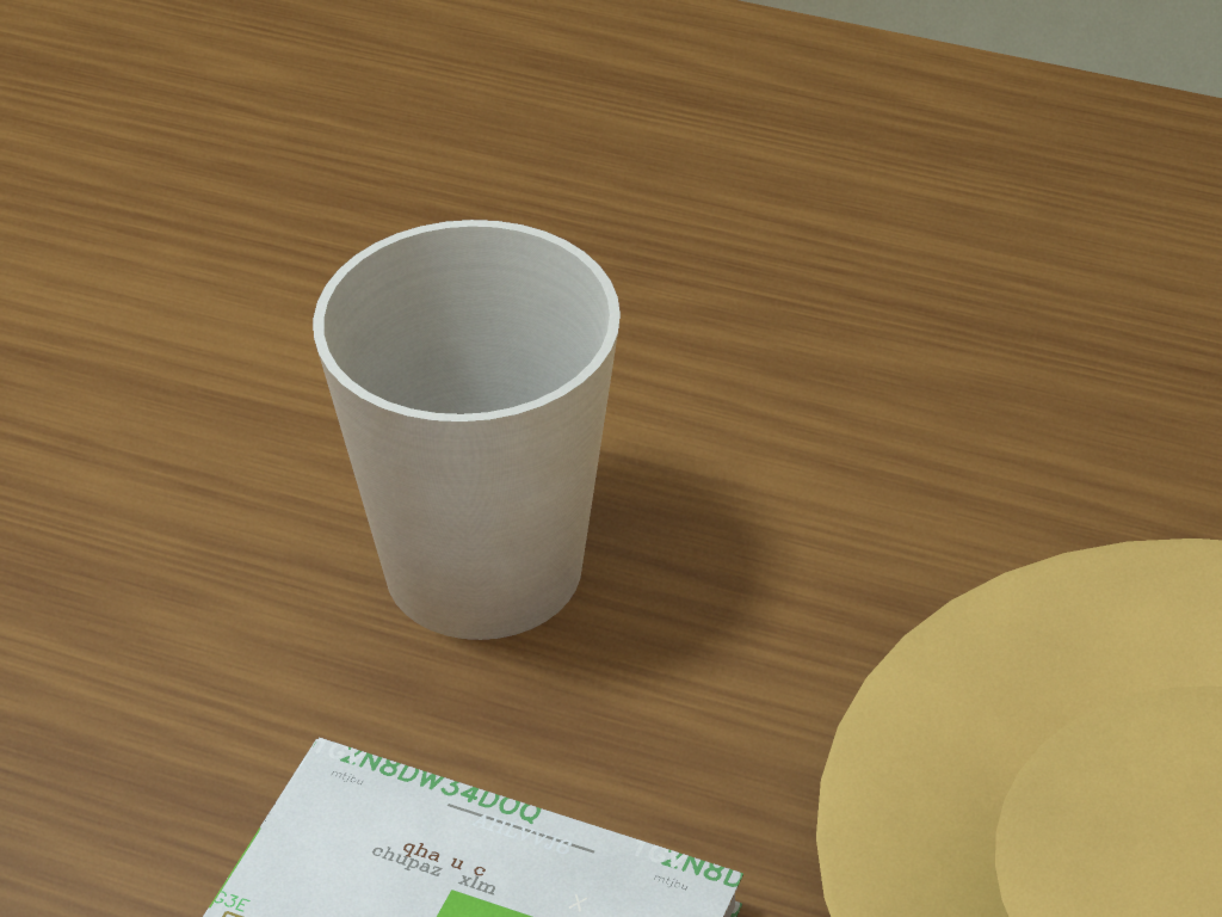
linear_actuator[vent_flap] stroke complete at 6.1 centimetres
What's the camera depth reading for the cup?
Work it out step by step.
Physical span ~ 12.4 cm
Edges: (438, 223), (553, 615)
Span in the image = sqrt((553 - 438)**2 + (615 - 223)**2) = 409 px
Focal length ~ 2720 px
Depth = focal length * physical span / span in the image = 2720 * 12.4 / 409 = 82.5 cm
